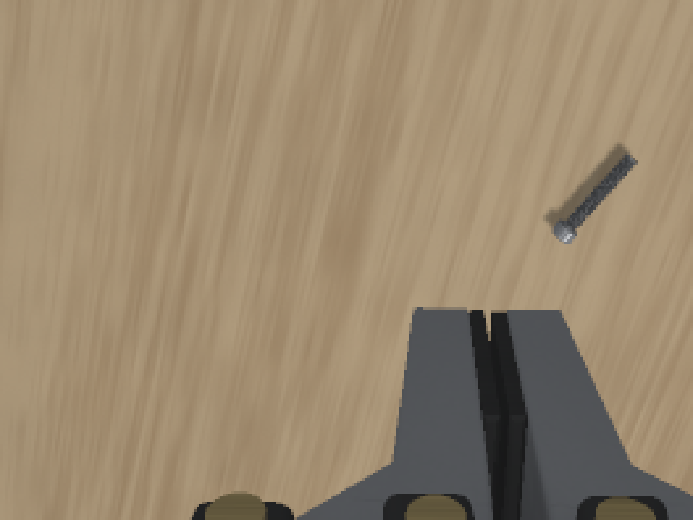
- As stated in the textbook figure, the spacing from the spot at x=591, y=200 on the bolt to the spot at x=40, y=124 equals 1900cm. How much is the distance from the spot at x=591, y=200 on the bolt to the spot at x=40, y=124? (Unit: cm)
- That 1900cm doesn't fit this picture. I'd estimate 22cm.
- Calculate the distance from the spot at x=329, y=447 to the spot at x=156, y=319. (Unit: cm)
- 10cm
